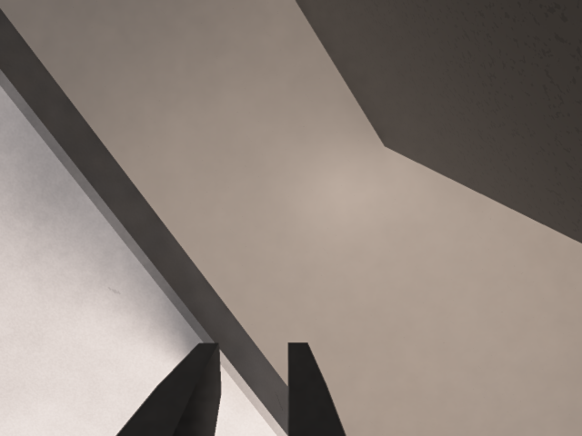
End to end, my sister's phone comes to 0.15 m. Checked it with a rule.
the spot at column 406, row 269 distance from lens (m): 1.068
